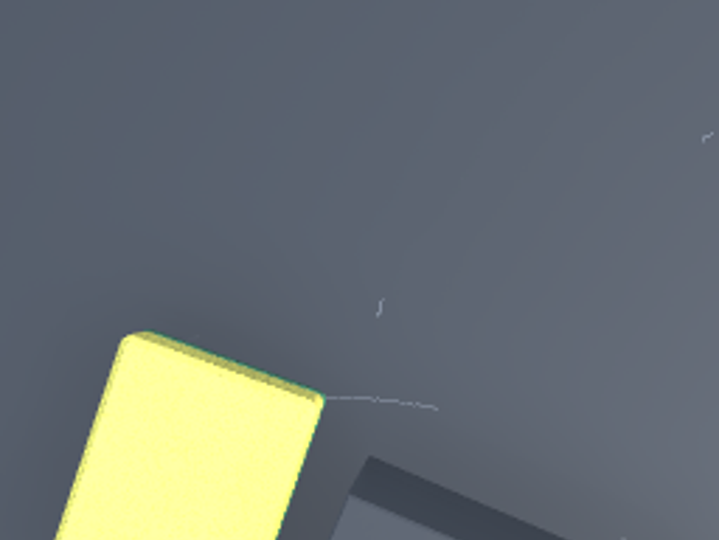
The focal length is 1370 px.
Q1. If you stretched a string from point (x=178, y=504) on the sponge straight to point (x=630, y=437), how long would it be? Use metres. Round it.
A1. 0.13 m.

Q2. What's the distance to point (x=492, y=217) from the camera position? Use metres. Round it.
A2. 0.4 m.

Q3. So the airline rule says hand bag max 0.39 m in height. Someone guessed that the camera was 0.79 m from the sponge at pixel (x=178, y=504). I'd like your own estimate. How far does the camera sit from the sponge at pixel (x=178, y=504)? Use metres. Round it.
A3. 0.39 m.

